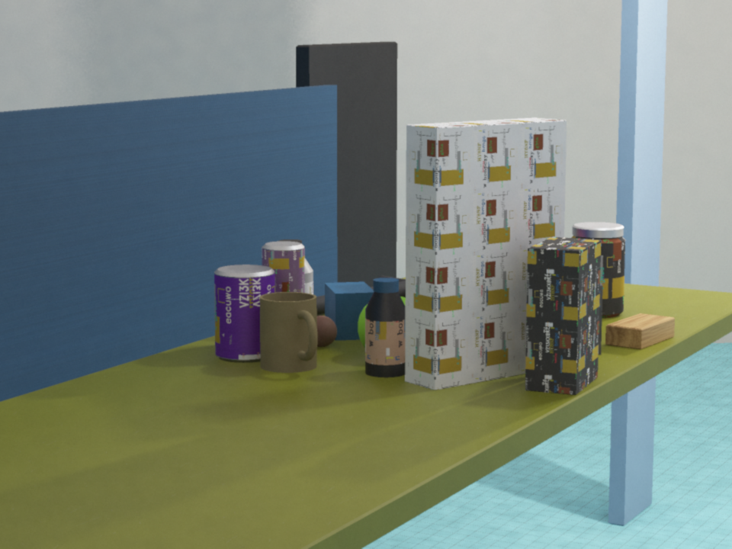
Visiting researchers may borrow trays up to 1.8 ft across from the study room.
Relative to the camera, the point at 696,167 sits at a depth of 19 ft.
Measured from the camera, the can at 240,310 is 6 ft away.
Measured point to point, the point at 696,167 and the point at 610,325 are 12 ft apart.
